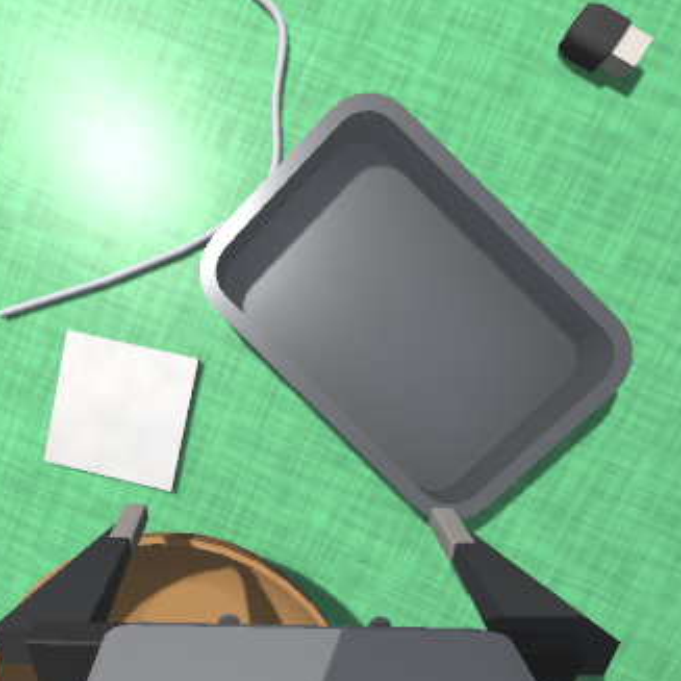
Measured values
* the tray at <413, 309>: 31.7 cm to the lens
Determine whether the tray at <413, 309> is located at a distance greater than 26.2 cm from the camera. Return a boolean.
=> true
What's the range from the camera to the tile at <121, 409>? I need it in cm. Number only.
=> 27.8
